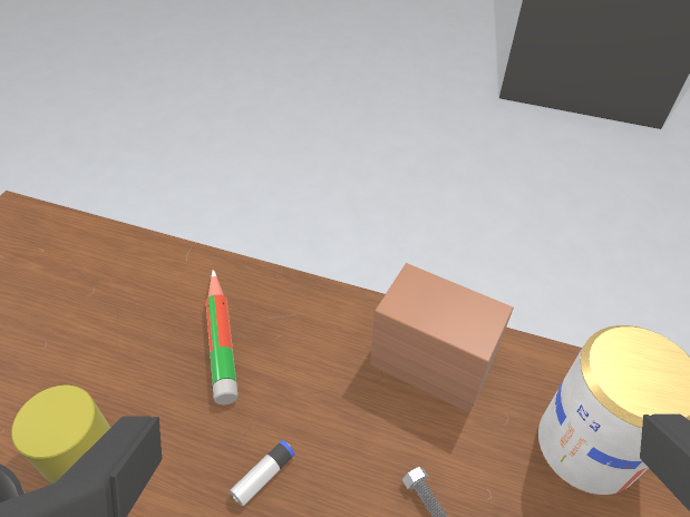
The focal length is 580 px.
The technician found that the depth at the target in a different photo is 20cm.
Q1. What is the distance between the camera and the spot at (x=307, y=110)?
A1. About 188.6cm.

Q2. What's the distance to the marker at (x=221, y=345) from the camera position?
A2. It's about 46.9cm away.

